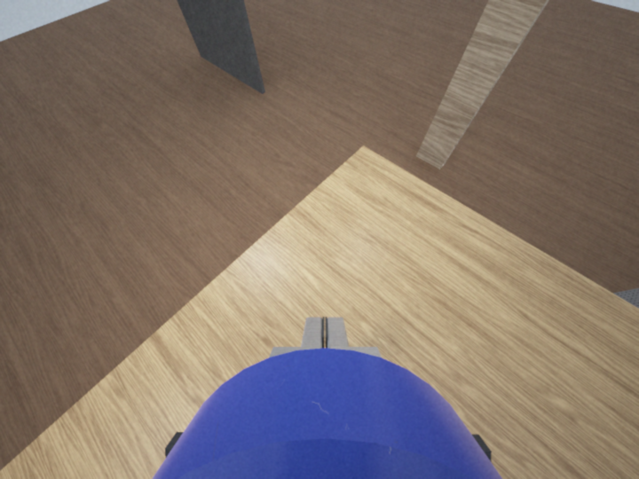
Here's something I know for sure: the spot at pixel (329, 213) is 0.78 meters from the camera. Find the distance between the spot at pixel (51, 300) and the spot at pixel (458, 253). about 2.36 meters
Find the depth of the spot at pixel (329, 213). 0.78 meters
